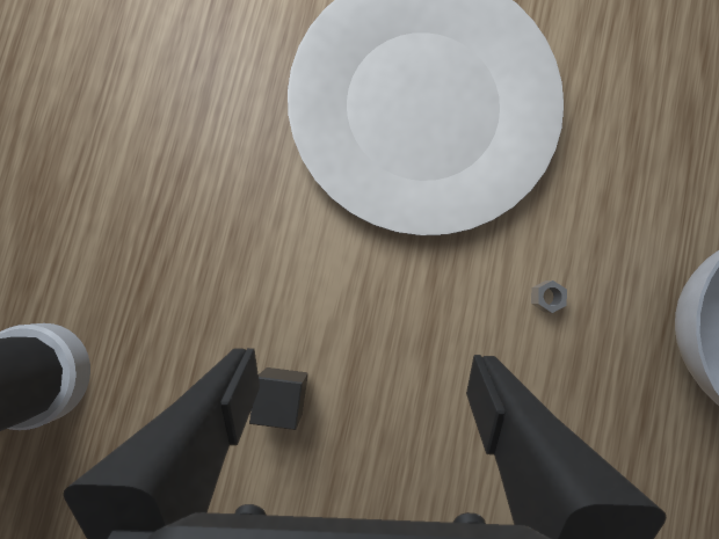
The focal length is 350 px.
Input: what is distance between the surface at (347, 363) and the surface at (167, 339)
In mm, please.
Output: 168
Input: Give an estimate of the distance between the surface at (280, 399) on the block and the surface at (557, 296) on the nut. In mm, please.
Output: 264
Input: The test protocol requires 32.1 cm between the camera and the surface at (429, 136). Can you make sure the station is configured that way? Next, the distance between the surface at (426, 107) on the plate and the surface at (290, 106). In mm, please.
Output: 129
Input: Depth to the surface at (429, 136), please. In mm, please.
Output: 337
